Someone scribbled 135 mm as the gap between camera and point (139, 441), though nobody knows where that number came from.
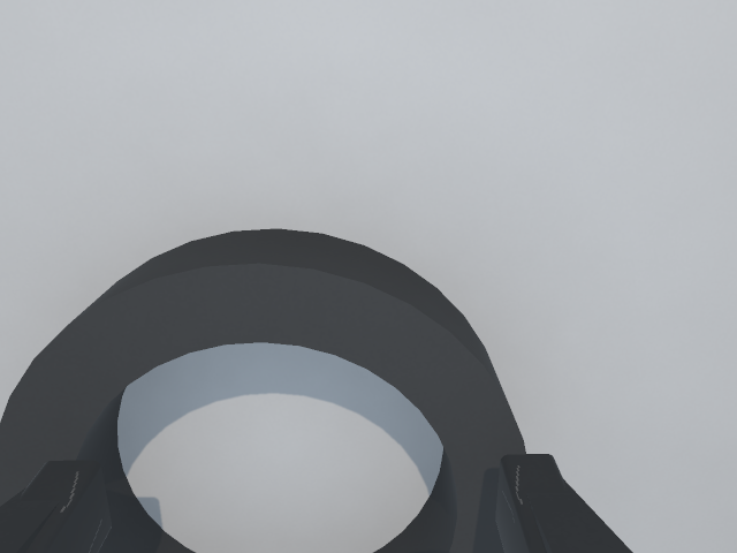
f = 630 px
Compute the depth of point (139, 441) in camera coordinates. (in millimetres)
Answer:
148
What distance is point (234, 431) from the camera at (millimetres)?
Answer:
148
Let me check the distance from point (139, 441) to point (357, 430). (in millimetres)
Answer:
50
